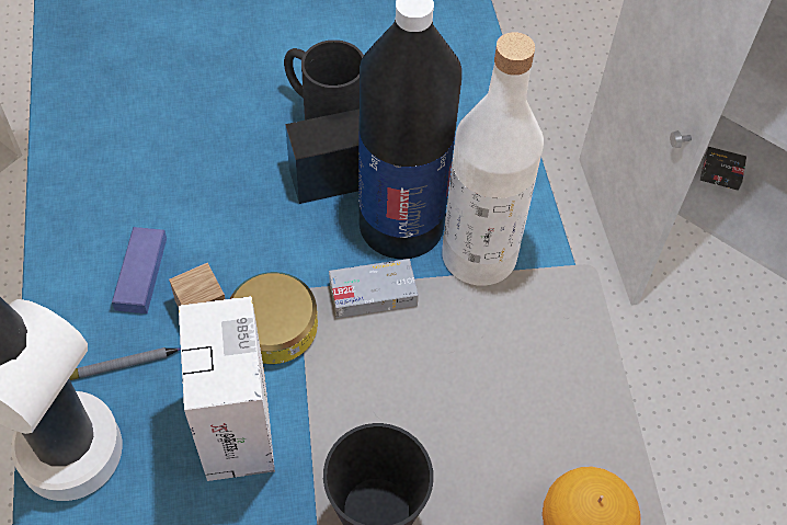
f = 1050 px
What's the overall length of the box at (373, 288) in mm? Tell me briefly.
Probably 81mm.
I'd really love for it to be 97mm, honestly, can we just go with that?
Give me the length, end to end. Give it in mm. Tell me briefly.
Approximately 81mm.
